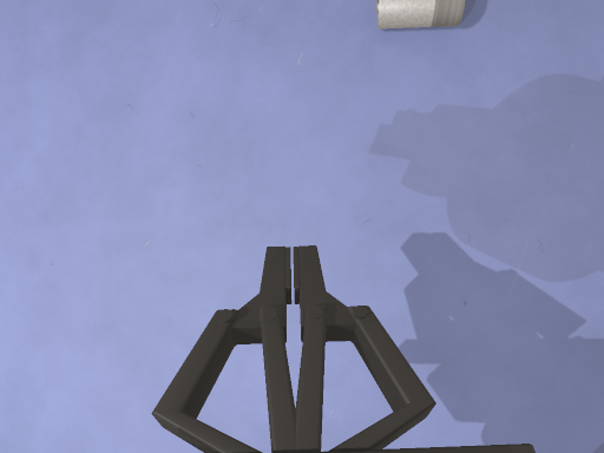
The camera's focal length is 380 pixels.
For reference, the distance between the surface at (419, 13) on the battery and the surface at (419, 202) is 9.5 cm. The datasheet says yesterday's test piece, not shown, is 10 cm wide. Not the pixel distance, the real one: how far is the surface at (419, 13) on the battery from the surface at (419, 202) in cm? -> 9.5
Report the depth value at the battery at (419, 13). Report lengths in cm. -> 19.2
